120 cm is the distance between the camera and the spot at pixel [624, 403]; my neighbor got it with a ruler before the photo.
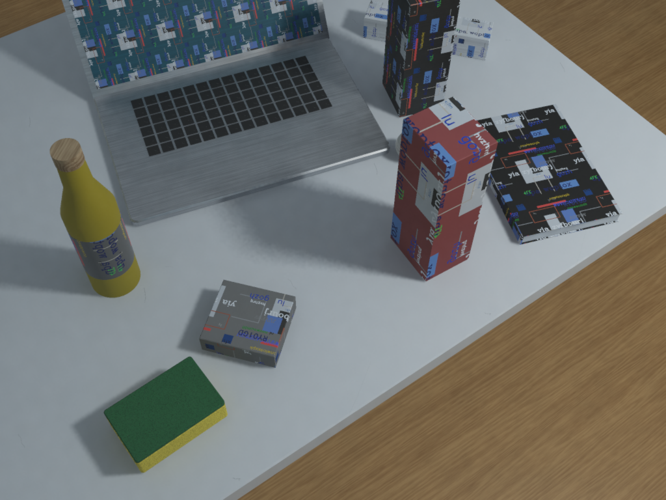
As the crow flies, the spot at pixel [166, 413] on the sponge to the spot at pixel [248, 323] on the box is 10.8 cm.
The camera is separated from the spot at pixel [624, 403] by 120 cm.
